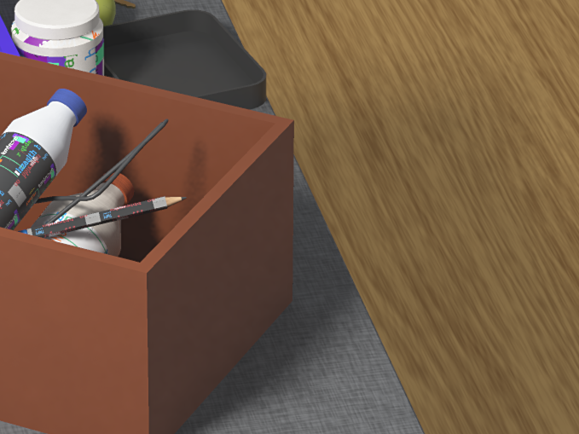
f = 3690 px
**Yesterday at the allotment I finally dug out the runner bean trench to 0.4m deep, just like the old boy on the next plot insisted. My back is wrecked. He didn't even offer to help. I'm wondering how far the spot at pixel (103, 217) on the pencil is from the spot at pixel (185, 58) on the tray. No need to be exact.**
~0.5m

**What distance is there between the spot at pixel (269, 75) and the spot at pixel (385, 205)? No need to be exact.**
0.4m or so.

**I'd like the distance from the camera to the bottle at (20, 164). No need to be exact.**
Approximately 2.9m.

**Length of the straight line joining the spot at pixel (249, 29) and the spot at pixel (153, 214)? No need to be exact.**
The distance is about 2.1m.

